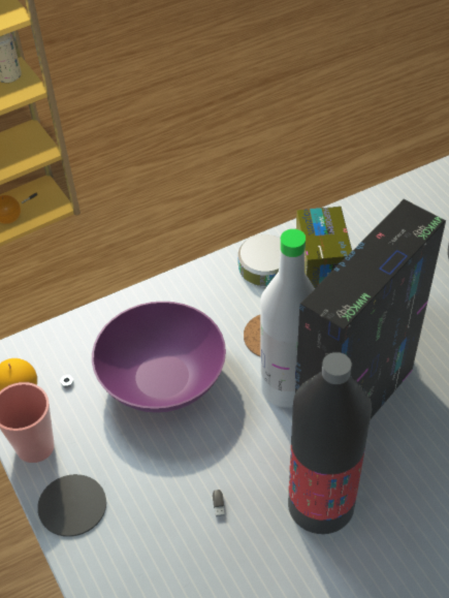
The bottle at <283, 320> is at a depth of 1.161m.
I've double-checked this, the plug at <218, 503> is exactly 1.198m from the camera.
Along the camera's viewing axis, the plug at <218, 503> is 1.198m out.
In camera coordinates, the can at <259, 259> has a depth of 1.44m.
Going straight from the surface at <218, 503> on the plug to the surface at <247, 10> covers 2.614m.
